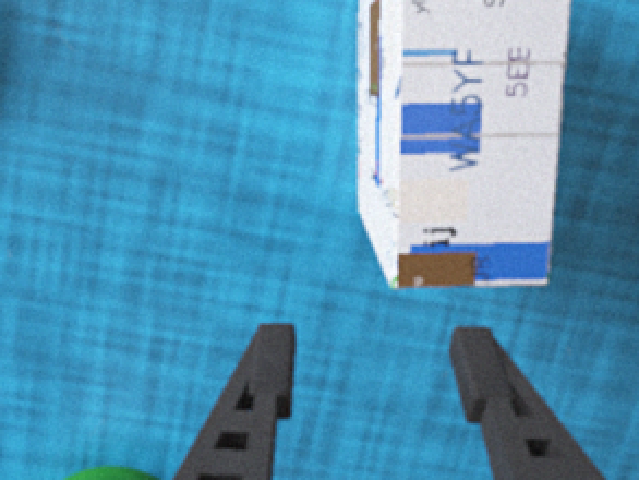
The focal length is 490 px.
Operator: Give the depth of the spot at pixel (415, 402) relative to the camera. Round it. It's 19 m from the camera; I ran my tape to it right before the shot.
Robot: About 19 centimeters, going by the photo. Is 19 m a typo?
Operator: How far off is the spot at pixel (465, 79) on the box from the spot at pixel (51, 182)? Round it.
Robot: approximately 13 centimeters
